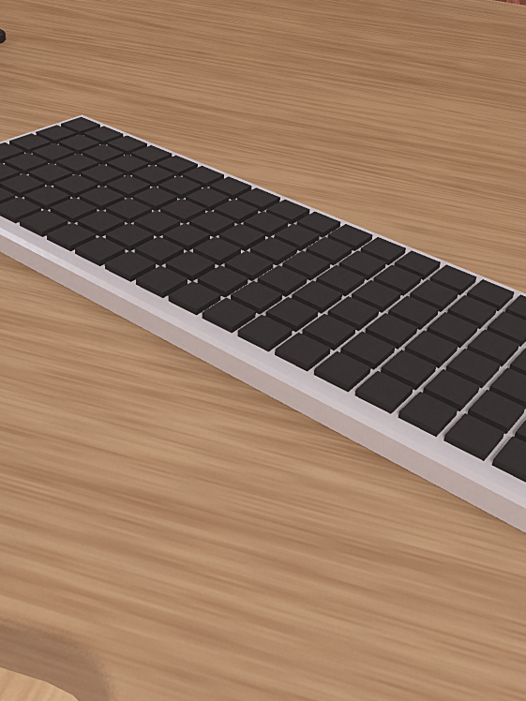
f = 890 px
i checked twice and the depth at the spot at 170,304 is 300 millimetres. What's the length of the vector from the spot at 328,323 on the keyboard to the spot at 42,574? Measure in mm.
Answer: ~122 millimetres
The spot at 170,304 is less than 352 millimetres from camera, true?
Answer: yep
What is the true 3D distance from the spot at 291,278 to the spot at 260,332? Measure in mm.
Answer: ~36 millimetres
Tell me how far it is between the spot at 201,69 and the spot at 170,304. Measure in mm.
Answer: ~274 millimetres
